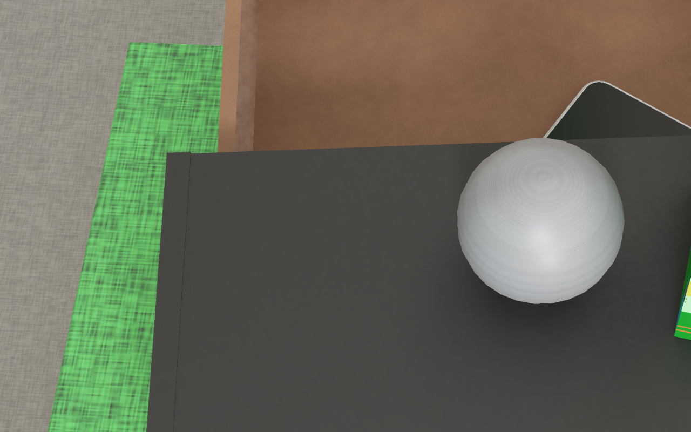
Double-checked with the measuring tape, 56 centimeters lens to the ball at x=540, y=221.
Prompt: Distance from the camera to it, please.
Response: Using the given value, 56 centimeters.

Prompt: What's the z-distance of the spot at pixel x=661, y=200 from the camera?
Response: 63.2 centimeters.

